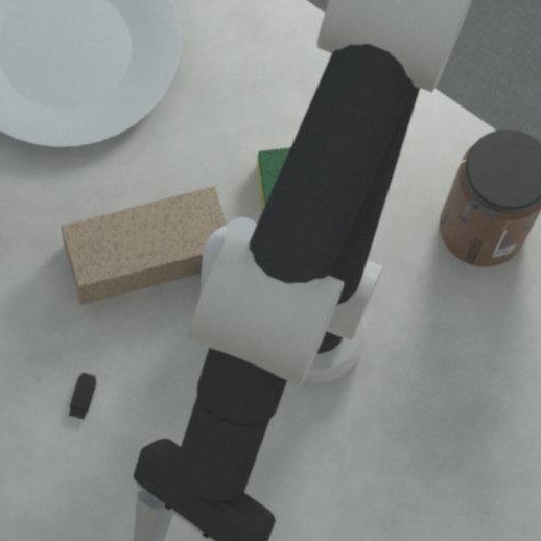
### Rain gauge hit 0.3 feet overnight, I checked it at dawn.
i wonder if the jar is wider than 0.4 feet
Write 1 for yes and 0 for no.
0

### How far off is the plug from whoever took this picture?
5.6 feet

